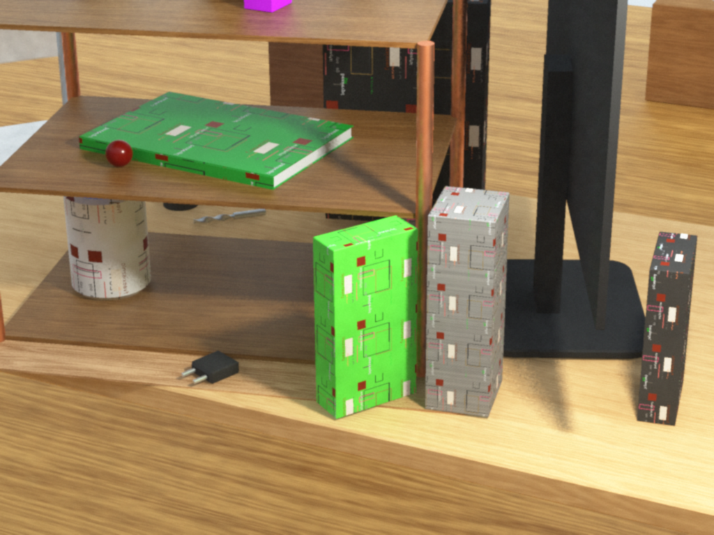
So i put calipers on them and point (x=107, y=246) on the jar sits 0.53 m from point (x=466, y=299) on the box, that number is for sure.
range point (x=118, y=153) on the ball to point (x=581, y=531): 1.9 m
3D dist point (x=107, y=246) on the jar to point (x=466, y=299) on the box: 0.53 m
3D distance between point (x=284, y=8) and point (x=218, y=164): 0.21 m
